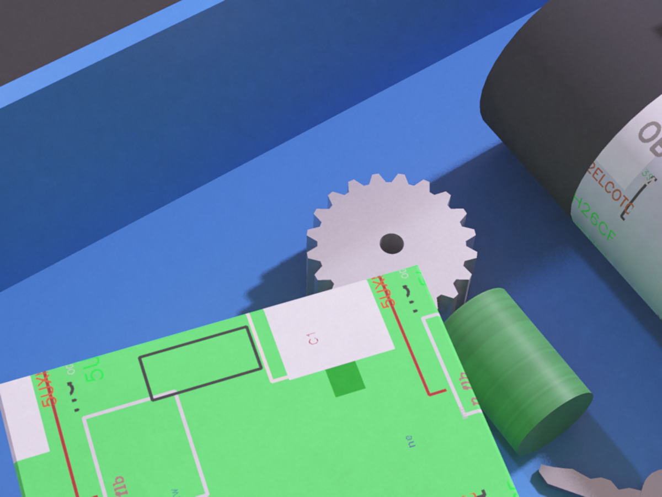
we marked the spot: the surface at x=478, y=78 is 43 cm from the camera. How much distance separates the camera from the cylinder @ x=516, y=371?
About 35.2 cm
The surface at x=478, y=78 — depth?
43 cm
